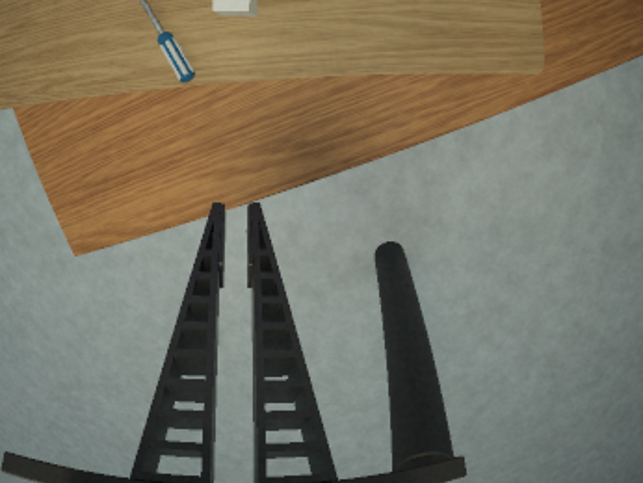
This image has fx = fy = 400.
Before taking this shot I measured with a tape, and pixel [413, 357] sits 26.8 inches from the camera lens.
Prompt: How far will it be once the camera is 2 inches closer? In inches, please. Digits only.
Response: 24.8

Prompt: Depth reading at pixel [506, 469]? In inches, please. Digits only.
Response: 62.7

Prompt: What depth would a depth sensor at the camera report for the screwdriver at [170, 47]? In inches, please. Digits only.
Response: 11.9

